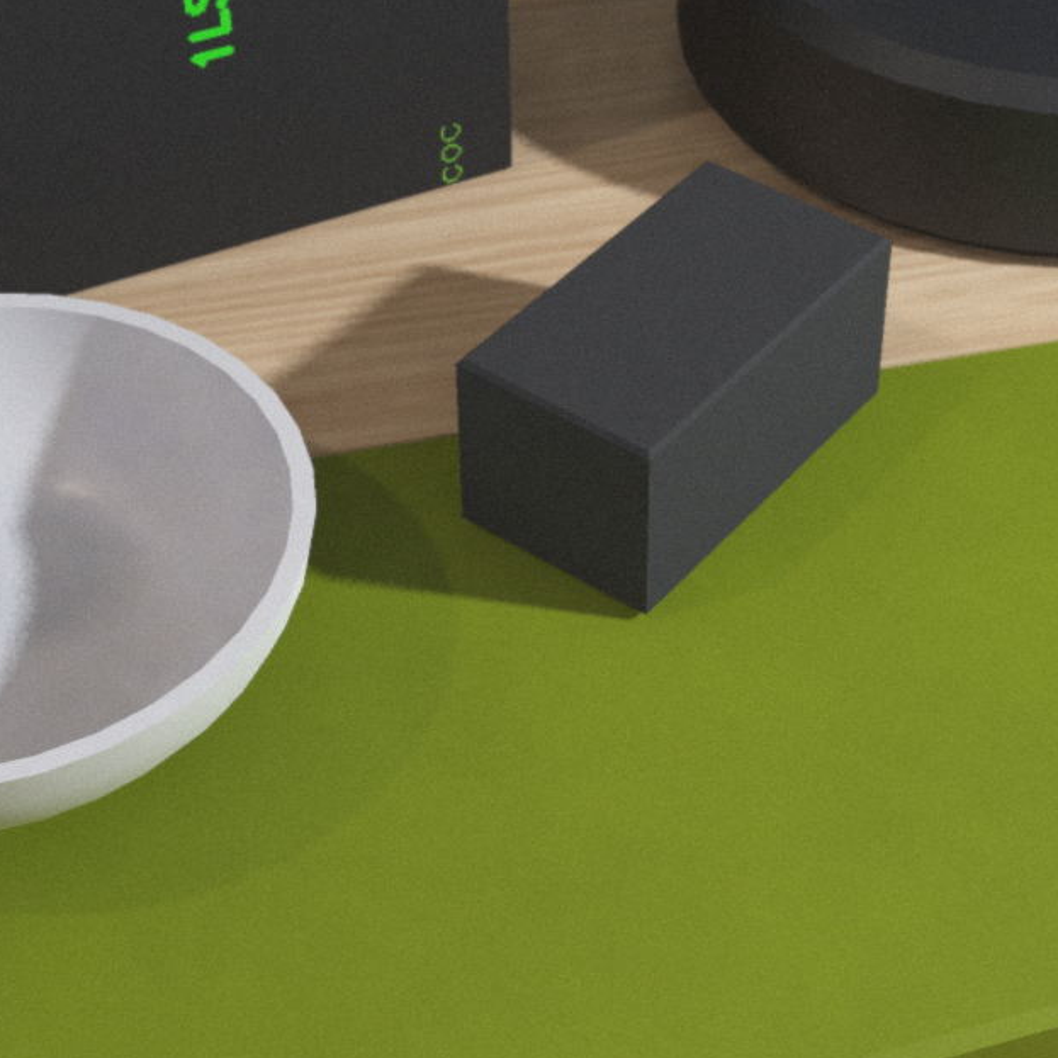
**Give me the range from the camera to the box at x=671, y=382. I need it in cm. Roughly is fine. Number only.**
37

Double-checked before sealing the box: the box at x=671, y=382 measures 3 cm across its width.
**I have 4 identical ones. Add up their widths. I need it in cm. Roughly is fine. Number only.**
12

